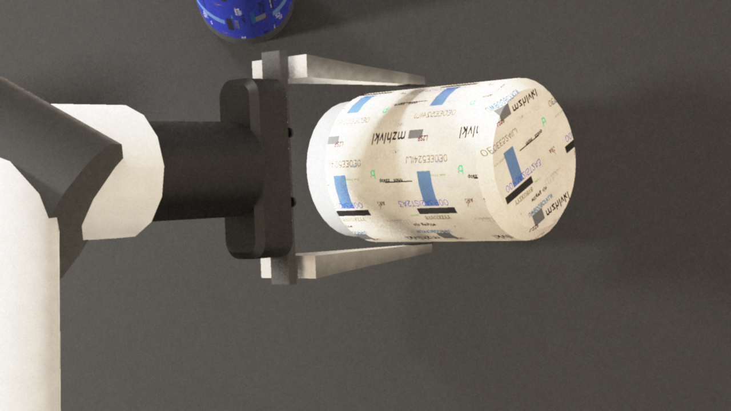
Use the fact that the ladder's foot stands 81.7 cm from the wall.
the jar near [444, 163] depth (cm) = 76
